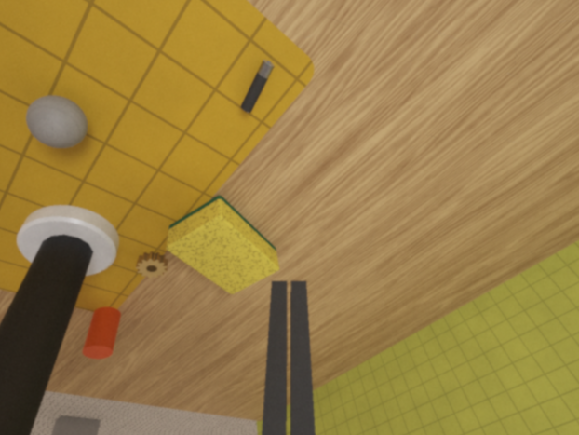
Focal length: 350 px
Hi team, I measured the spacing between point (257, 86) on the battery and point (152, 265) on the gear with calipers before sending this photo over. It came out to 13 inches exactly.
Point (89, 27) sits 13 inches from the camera.
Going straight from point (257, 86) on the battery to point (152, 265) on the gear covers 13 inches.
